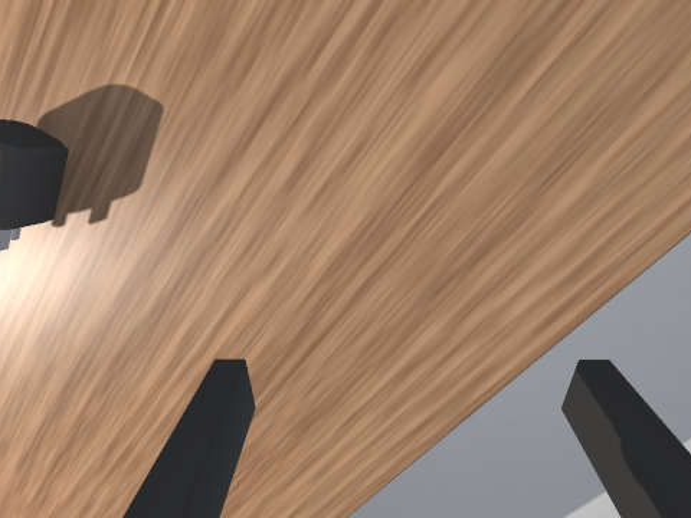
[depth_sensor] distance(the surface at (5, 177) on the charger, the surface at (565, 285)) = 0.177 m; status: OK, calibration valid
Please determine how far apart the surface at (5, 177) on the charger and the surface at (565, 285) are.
I get 0.177 m.
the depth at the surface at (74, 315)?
0.16 m from the camera.
